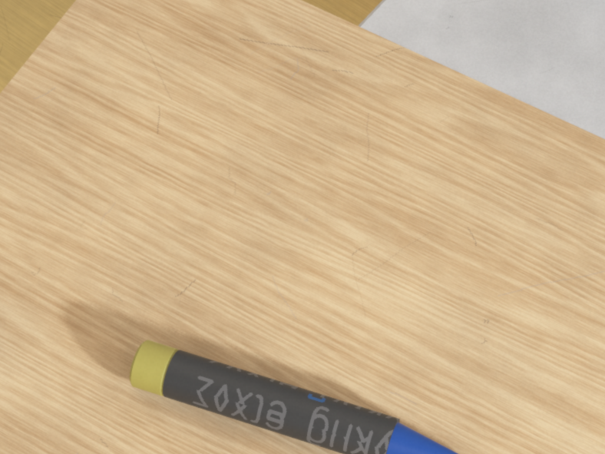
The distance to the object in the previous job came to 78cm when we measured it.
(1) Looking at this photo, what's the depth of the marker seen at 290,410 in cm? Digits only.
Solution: 54.6
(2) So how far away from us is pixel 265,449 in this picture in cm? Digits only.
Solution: 55.7
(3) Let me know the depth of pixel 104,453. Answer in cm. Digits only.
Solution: 55.9
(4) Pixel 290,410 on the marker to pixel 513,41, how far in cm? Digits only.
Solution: 19.1
